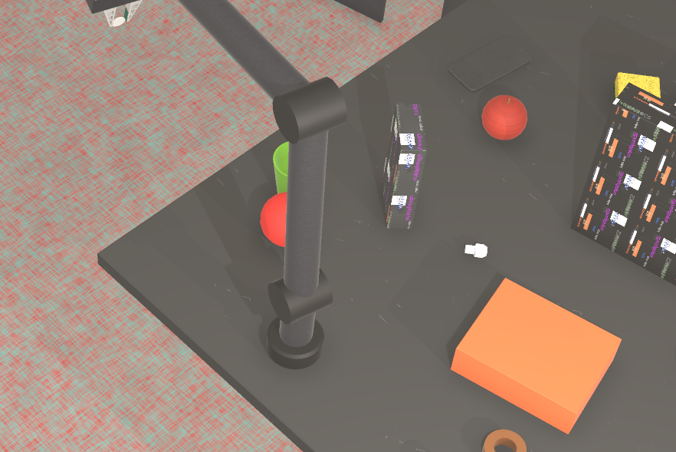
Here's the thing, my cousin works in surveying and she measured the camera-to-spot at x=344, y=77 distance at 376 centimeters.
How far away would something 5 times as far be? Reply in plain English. That comes to 1880 centimeters.
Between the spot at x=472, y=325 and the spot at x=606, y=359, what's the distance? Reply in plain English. 20 centimeters
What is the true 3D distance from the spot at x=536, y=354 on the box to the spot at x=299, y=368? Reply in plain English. 34 centimeters
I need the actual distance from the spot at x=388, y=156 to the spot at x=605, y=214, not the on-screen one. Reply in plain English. Straight line: 34 centimeters.
